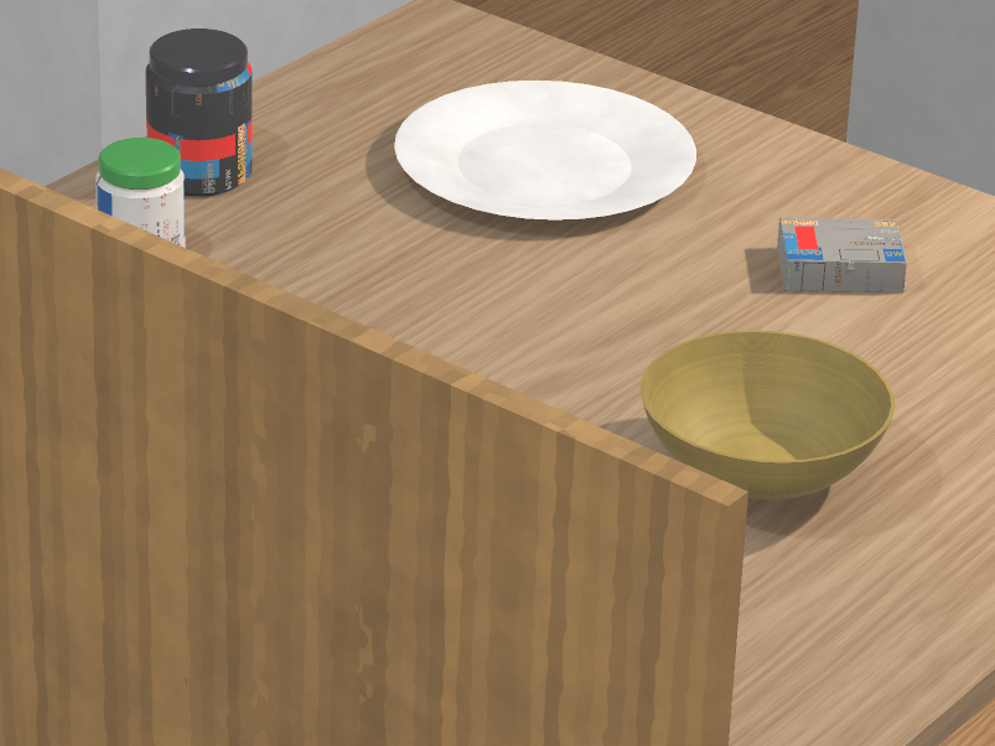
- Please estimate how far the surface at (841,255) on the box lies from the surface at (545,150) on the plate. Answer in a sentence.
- A string stretched from the surface at (841,255) on the box to the surface at (545,150) on the plate would measure 0.32 metres.
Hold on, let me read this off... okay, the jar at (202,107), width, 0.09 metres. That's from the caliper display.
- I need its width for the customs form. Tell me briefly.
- Edge to edge, the jar at (202,107) spans 0.09 metres.
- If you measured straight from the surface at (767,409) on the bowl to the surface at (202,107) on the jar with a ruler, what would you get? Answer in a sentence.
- A straight line from the surface at (767,409) on the bowl to the surface at (202,107) on the jar would be 0.59 metres long.
